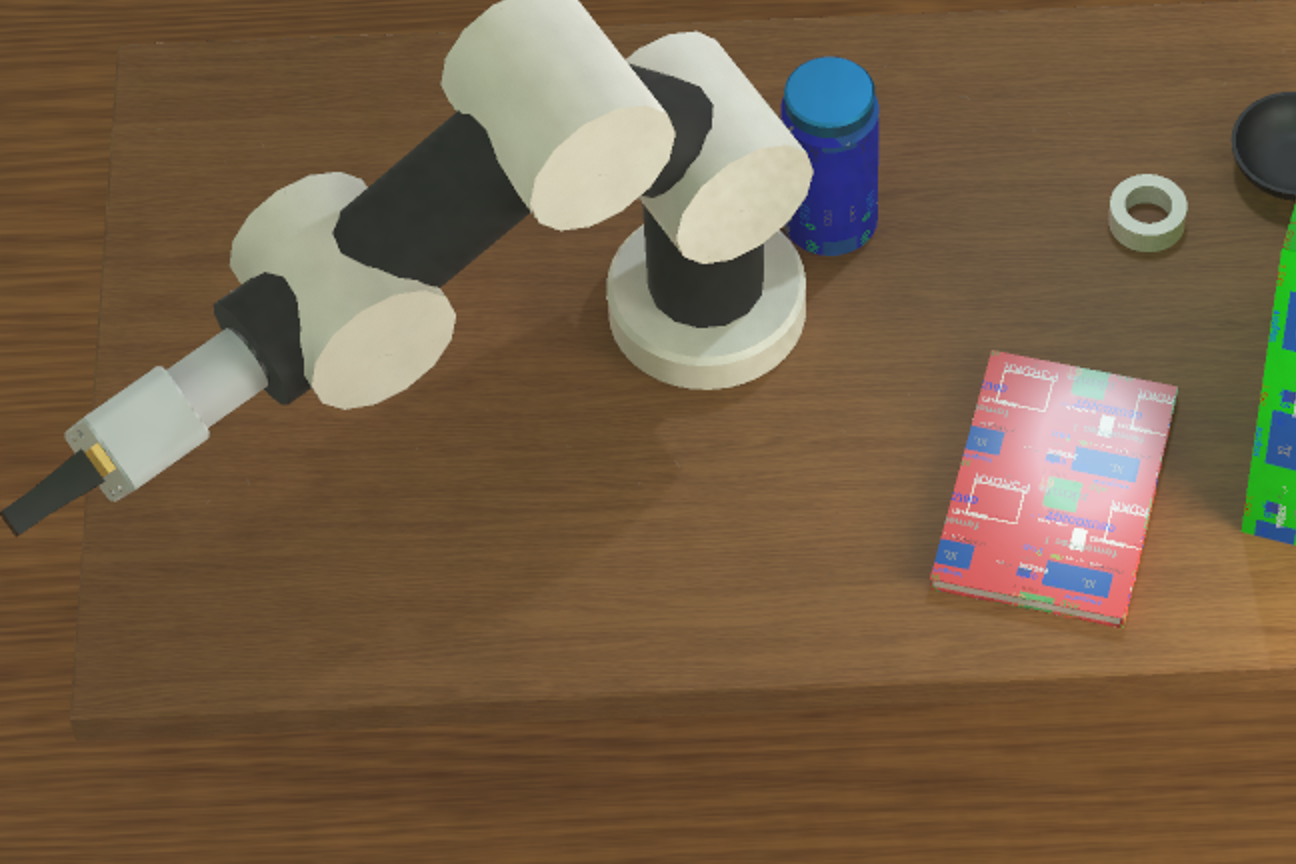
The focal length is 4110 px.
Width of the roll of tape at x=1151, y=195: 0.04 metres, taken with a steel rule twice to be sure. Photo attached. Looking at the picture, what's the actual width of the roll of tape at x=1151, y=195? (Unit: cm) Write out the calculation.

Actual span = 4.0 cm (as stated)
Answer: 4.0 cm
